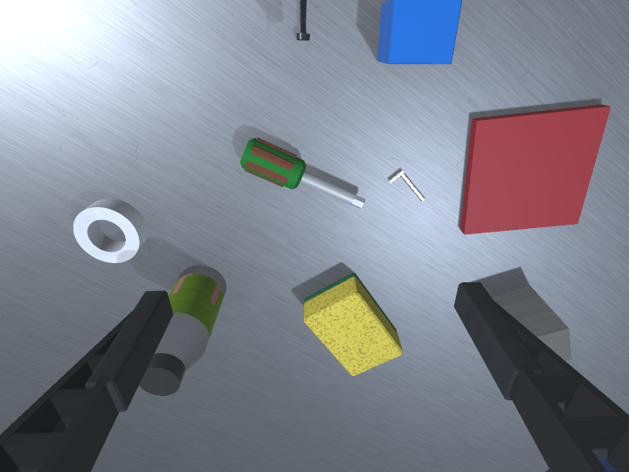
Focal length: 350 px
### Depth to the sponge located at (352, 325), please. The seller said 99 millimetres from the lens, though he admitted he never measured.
336 millimetres.

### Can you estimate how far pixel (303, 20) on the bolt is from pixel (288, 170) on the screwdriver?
103 millimetres.

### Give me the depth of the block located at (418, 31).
212 millimetres.

